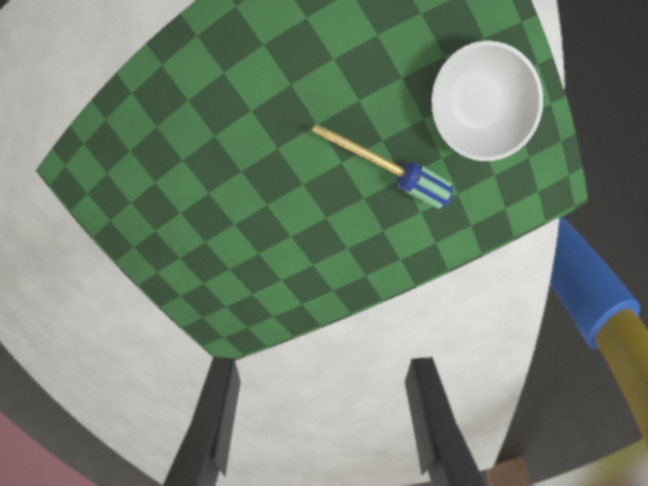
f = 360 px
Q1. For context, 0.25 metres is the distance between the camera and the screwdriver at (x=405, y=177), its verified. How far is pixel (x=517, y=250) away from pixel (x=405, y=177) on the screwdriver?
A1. 0.15 metres

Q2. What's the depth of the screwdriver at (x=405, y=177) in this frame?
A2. 0.25 metres

